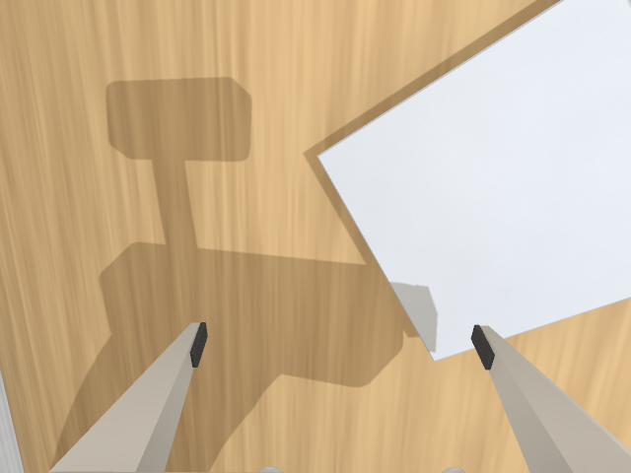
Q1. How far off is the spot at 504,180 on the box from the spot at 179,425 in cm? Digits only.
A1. 26.4

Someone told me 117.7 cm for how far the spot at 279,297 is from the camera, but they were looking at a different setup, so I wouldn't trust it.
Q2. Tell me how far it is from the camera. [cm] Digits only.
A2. 23.4

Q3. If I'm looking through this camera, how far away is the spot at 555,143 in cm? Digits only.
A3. 14.7

